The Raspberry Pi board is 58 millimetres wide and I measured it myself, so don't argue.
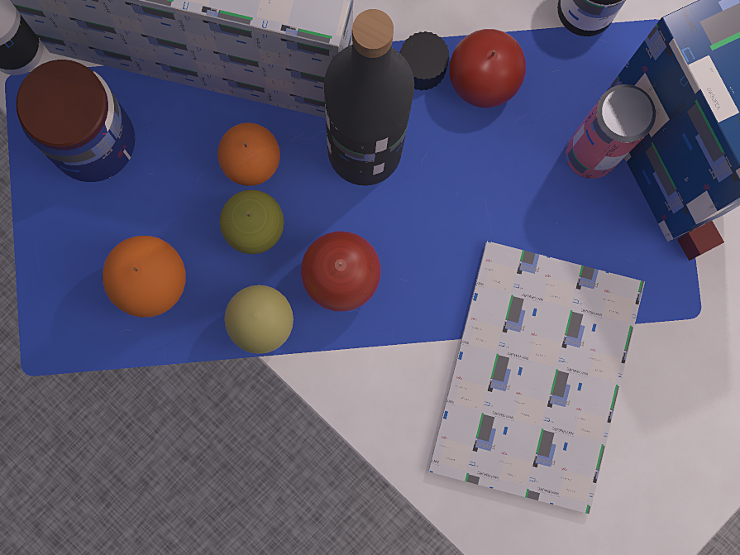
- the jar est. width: 86 millimetres
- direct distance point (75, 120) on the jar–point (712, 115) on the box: 549 millimetres
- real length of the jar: 131 millimetres
